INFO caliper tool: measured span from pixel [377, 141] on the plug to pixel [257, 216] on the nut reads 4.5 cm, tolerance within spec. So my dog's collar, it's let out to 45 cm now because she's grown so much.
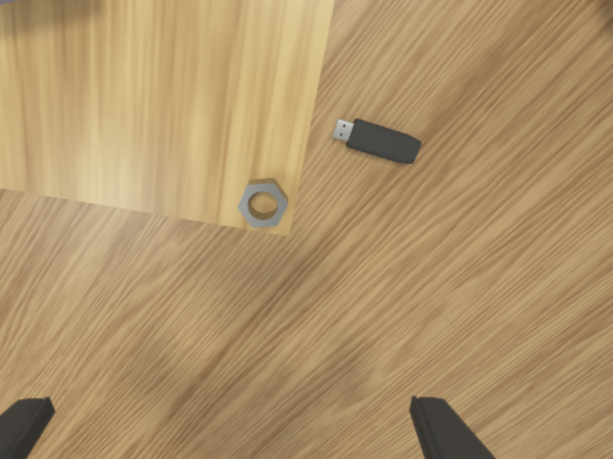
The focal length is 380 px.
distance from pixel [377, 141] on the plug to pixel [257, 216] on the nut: 4.5 cm.
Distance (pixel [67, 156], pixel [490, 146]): 13.7 cm.
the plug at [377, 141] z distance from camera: 12 cm.
